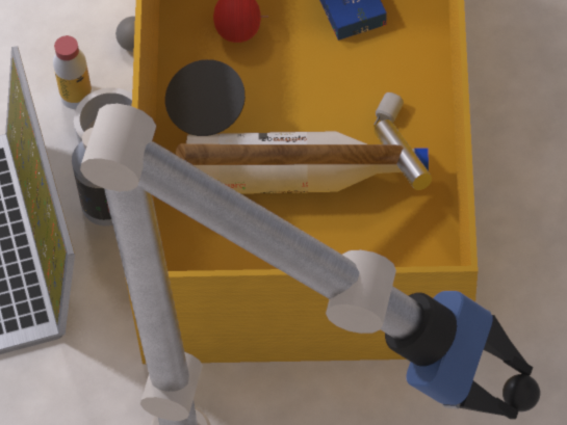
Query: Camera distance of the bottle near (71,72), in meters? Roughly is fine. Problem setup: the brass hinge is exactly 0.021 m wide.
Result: ~2.9 m.
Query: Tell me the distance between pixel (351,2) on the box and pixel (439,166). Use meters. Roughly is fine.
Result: ~0.3 m.
